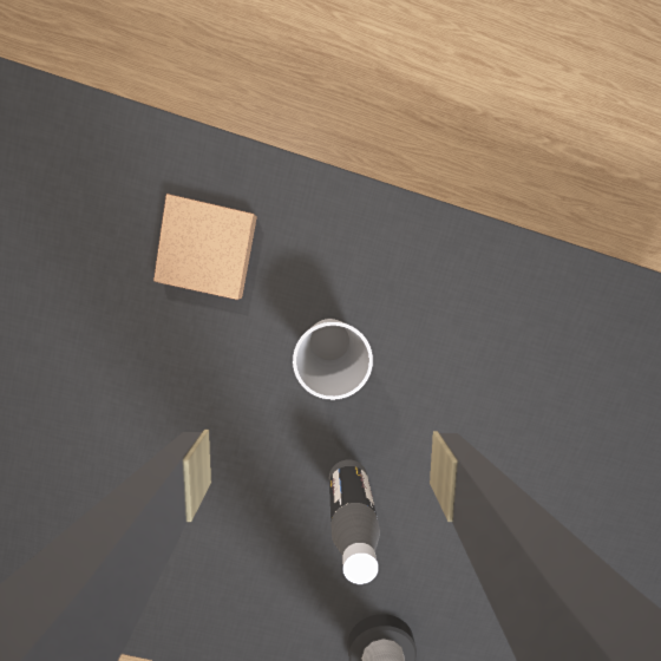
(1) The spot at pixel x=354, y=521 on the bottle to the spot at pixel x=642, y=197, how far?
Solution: 55.6 inches.
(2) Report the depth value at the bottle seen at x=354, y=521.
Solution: 14.4 inches.
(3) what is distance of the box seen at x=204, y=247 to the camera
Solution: 15.8 inches.
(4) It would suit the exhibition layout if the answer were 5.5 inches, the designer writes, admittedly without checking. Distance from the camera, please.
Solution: 15.8 inches.
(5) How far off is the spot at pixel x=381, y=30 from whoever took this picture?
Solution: 43.6 inches.
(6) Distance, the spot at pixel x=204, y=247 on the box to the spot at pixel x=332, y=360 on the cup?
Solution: 7.3 inches.
